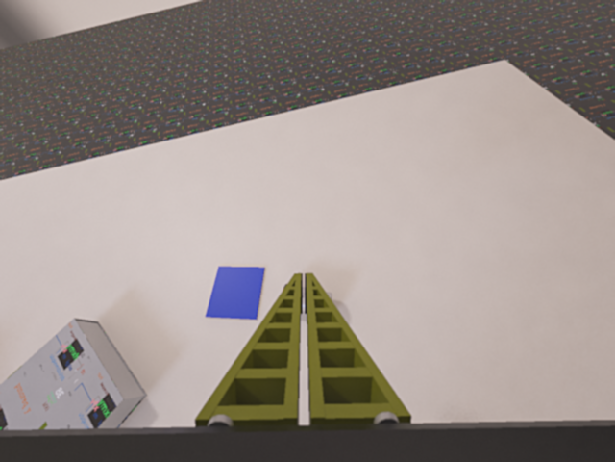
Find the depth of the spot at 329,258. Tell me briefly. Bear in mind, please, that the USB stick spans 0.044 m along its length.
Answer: About 0.331 m from the camera.
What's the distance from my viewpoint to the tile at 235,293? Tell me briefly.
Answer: Around 0.319 m.
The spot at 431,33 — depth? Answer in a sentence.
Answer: It's about 1.901 m away.
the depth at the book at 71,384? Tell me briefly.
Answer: Estimated at 0.257 m.
